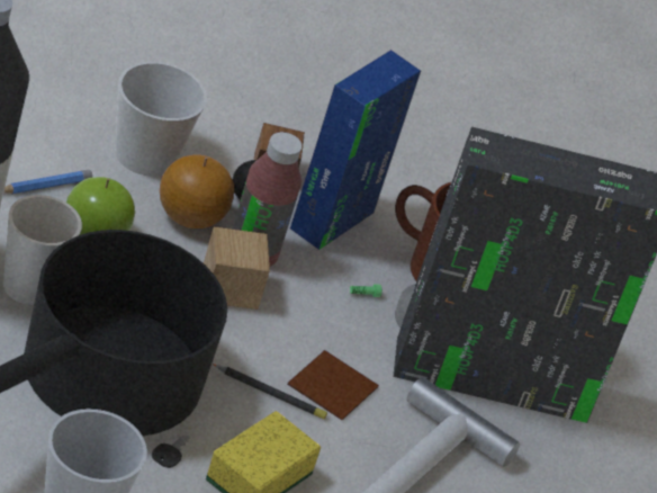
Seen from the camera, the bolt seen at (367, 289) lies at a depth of 3.1 m.
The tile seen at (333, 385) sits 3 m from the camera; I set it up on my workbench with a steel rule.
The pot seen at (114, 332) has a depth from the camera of 3 m.
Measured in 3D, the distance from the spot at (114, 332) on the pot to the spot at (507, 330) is 0.4 m.
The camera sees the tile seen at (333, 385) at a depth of 3 m.
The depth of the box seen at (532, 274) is 2.9 m.
